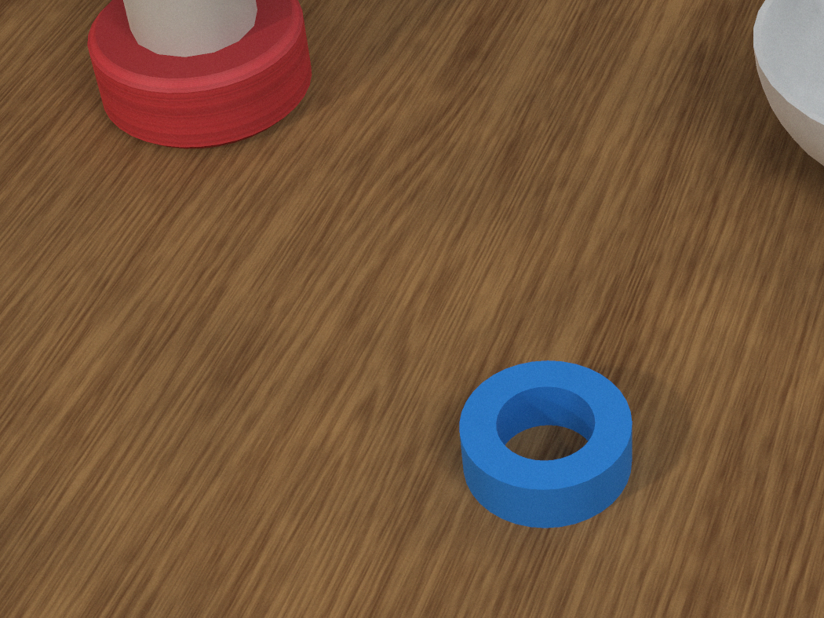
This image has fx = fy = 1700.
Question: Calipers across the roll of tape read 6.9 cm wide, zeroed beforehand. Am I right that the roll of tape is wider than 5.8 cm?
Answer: yes

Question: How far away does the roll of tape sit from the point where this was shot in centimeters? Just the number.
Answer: 67.6

